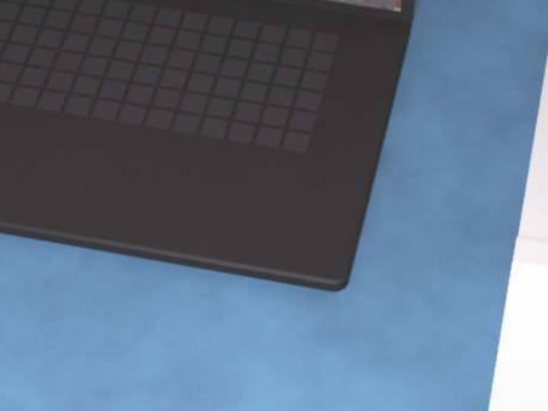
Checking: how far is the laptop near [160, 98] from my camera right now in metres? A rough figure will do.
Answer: It's 1.21 m away.
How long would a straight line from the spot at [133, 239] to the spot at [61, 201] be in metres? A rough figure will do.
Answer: About 0.06 m apart.
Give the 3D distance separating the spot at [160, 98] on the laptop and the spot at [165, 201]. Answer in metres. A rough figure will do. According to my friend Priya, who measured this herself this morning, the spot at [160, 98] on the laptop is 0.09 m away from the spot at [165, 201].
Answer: From what you told me, 0.09 m.
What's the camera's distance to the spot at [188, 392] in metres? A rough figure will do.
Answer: 1.07 m from the camera.
